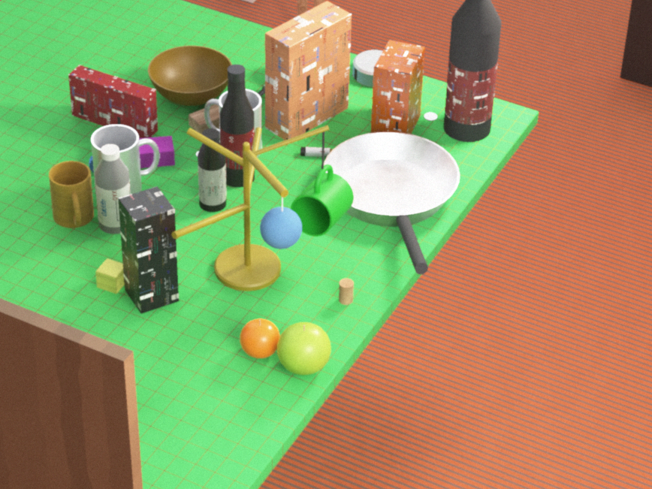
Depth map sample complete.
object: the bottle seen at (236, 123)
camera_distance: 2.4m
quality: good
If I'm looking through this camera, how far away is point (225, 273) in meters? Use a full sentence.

The camera is separated from point (225, 273) by 2.3m.

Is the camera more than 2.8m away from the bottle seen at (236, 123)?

No.

